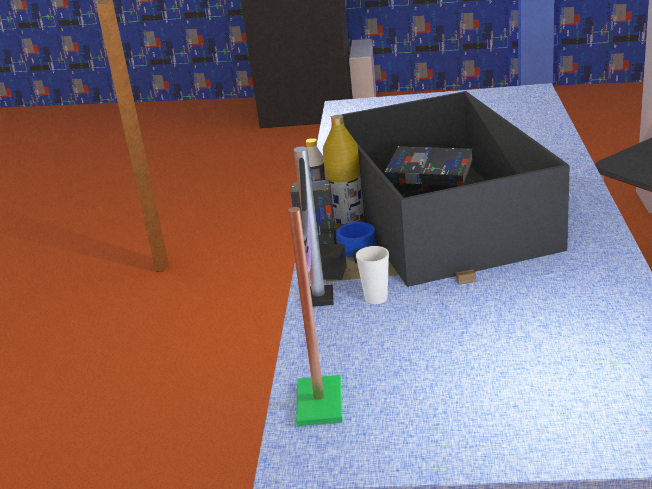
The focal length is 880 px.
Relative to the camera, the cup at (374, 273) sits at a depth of 6.3 feet.
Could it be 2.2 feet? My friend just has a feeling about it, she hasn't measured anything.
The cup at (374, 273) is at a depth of 6.3 feet.
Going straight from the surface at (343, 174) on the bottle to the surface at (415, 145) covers 1.4 feet.
